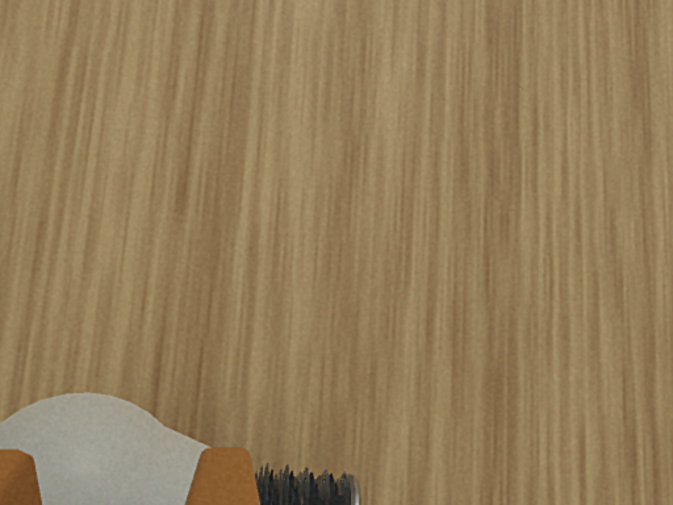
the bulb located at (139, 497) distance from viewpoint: 15.2 centimetres.
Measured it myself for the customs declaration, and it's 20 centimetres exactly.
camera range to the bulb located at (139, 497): 20 centimetres.
